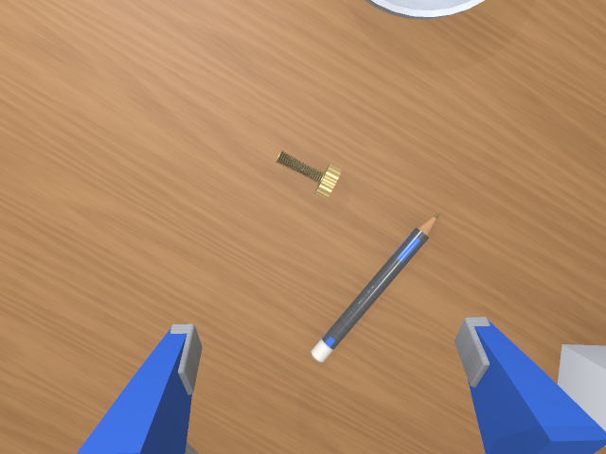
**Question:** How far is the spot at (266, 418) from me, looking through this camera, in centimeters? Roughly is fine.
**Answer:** 23 cm

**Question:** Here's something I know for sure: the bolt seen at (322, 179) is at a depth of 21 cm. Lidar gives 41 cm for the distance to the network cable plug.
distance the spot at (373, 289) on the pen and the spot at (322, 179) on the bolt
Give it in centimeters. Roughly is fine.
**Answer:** 7 cm

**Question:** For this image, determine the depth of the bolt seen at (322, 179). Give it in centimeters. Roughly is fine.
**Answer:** 21 cm

